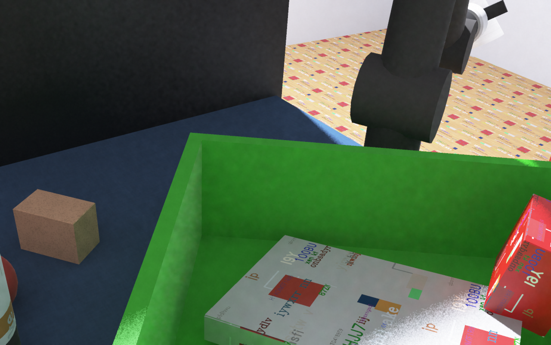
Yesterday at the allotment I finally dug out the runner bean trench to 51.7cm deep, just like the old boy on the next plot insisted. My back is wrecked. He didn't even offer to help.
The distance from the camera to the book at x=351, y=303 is 48.7cm.
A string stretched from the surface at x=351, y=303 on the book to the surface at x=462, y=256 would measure 19.7cm.
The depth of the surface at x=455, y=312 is 48.1cm.
